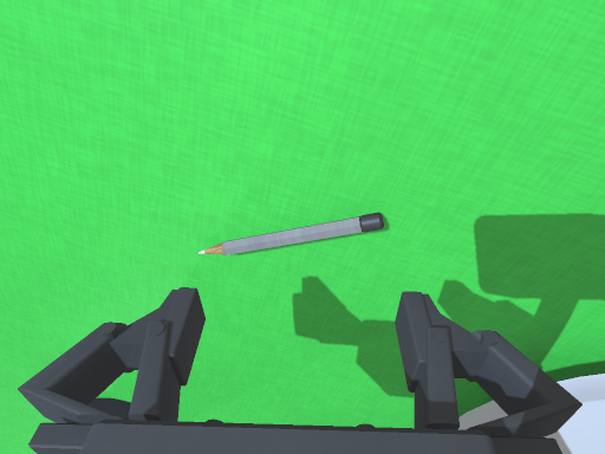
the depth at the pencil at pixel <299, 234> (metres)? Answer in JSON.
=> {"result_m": 0.182}
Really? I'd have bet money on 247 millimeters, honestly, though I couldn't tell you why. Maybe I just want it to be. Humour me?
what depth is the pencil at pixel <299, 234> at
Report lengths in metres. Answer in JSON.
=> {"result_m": 0.182}
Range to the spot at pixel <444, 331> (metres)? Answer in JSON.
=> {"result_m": 0.11}
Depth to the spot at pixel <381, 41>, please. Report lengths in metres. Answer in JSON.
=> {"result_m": 0.132}
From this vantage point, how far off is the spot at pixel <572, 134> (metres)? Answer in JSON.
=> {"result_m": 0.141}
